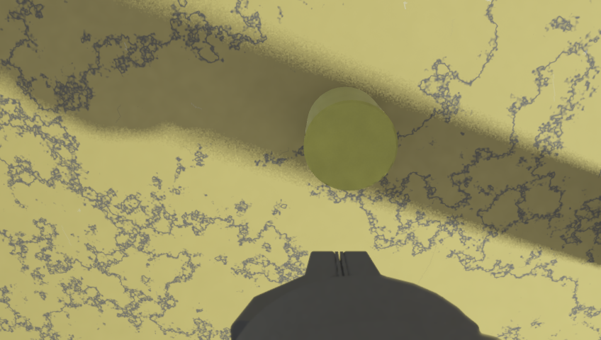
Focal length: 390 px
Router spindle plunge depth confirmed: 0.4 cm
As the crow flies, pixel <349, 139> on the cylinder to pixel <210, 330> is 22 cm.
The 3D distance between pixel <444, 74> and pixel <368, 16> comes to 6 cm.
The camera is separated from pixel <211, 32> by 26 cm.
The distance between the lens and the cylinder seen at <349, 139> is 21 cm.
